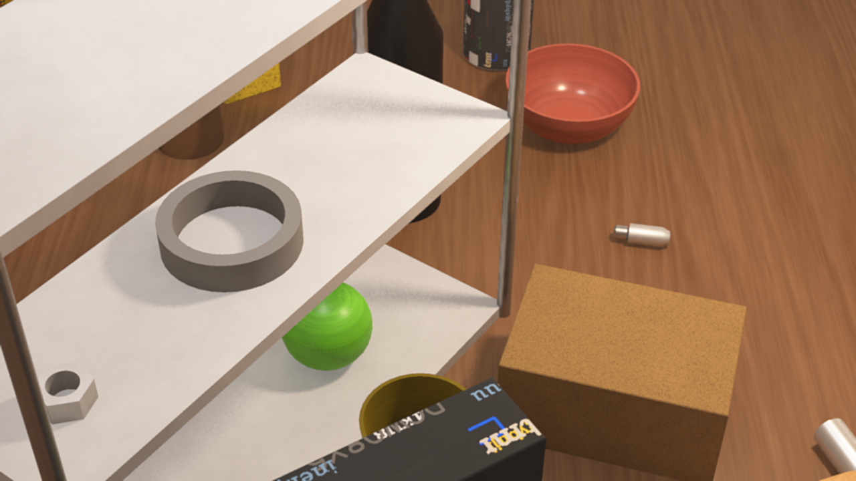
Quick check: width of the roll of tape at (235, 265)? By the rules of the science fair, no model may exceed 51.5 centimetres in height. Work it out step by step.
Distance ~ 88.3 cm
Opposite edges: (157, 237), (302, 225)
Size in pixels = sqrt((302 - 157)**2 + (237 - 225)**2) = 145 px
Focal length ~ 1330 px
Physical size = distance * size in pixels / focal length = 88.3 * 145 / 1330 = 9.6 cm
